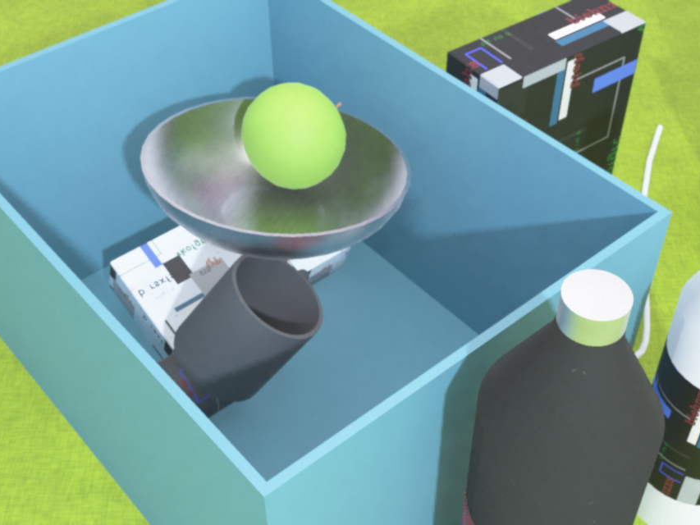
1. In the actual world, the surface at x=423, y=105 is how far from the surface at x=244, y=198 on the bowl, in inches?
5.8 inches
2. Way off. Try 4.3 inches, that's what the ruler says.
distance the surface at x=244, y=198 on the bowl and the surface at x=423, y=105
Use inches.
4.3 inches
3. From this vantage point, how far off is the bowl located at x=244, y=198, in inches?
21.8 inches
